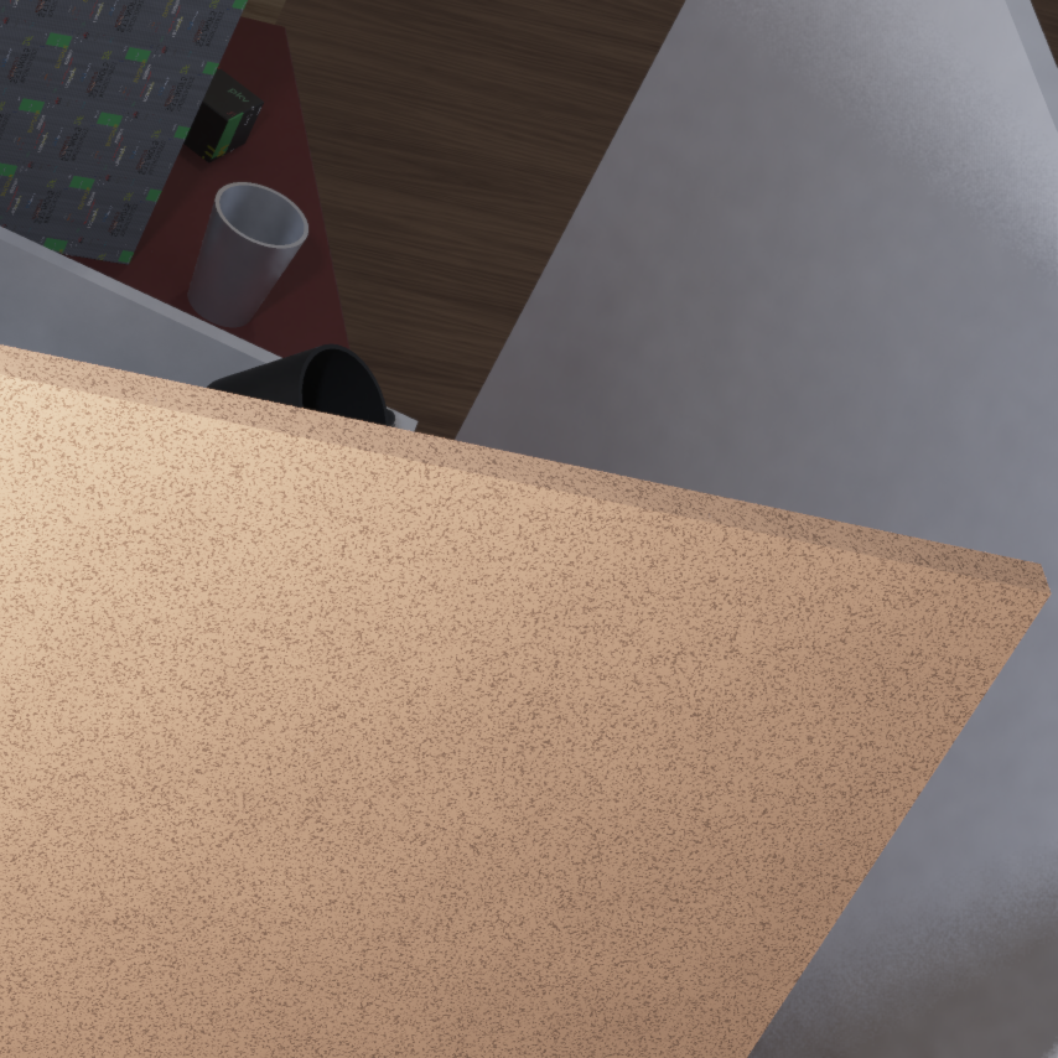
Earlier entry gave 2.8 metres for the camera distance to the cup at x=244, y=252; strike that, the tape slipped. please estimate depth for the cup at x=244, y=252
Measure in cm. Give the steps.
Actual span ≈ 5.7 cm
Endpoints: (206, 231), (278, 279)
Span in the image = √((278 - 206)² + (279 - 231)²) = 87 px
Focal length ≈ 4520 px
Depth = focal length · actual span / span in the image = 4520 · 5.7 / 87 = 296.1 cm
